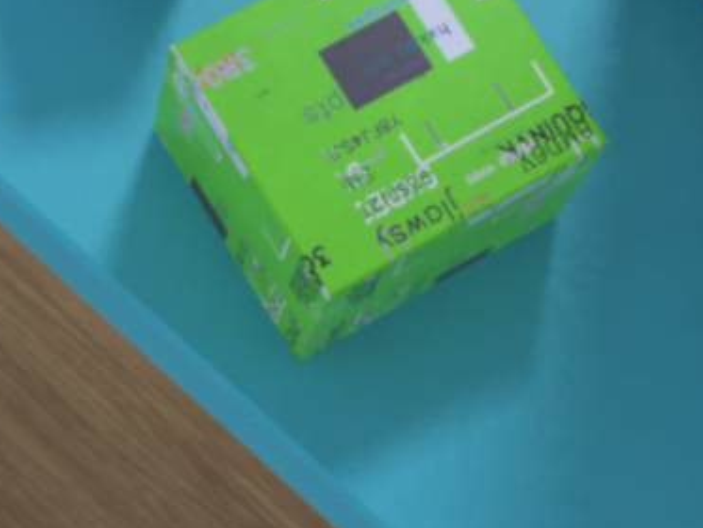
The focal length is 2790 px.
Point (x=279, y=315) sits 0.645 m from the camera.
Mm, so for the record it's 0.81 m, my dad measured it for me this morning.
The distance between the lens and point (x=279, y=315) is 0.81 m.
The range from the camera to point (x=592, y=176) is 0.848 m.
